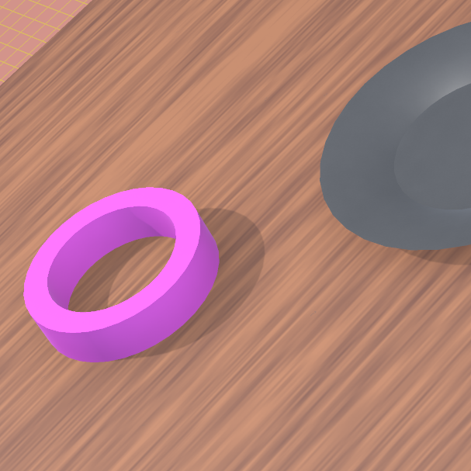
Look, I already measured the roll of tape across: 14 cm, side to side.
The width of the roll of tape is 14 cm.
